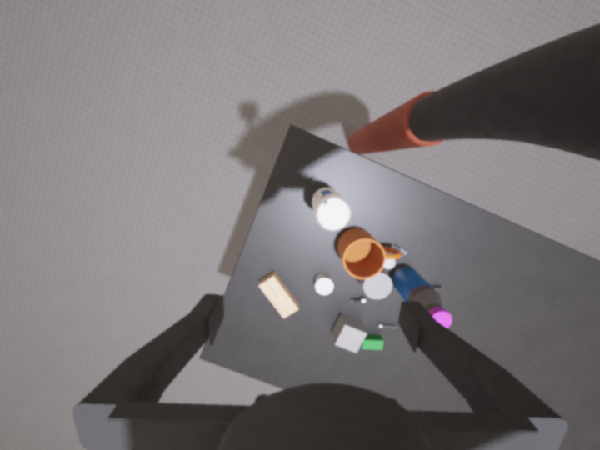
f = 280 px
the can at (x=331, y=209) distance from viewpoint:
15.7 inches
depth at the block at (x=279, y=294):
21.5 inches
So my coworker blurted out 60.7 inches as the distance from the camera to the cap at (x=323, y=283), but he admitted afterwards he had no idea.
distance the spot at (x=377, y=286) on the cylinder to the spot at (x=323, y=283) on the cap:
4 inches
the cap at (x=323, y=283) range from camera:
21.3 inches
